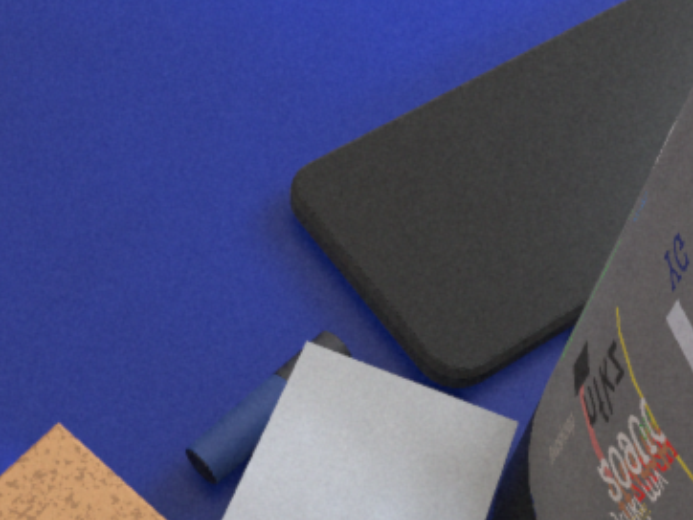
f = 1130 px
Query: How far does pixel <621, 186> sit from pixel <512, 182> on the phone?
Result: 28 millimeters
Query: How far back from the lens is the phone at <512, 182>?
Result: 295 millimeters
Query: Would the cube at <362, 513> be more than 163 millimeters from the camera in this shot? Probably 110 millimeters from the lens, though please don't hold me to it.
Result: yep
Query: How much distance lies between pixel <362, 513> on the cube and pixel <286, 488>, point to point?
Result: 15 millimeters
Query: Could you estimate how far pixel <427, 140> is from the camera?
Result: 301 millimeters
